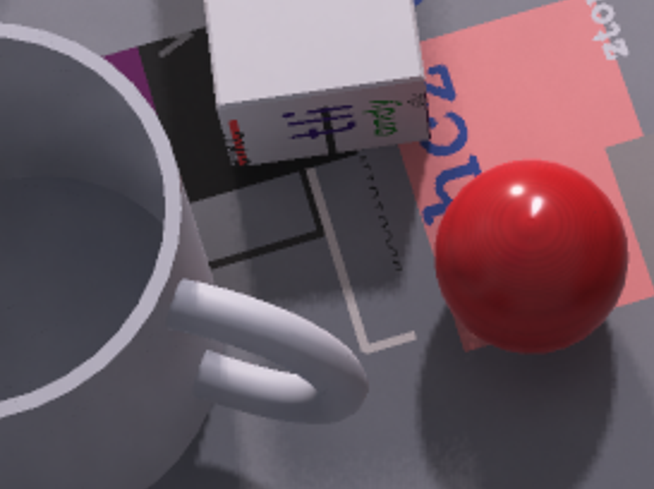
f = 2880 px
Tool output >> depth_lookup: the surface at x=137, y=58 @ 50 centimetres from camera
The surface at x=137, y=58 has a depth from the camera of 50 centimetres.
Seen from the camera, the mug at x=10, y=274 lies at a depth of 48 centimetres.
